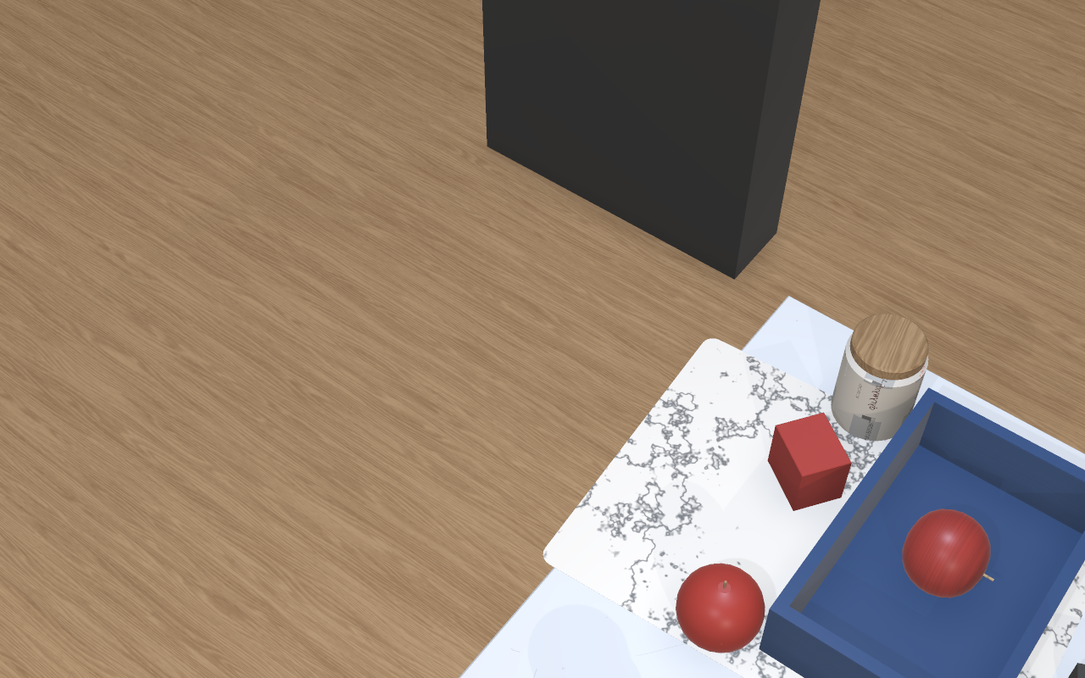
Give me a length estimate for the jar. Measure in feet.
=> 0.4 ft
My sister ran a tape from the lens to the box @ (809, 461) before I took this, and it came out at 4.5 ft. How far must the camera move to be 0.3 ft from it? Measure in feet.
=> 4.2 ft
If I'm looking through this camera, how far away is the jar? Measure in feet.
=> 4.5 ft
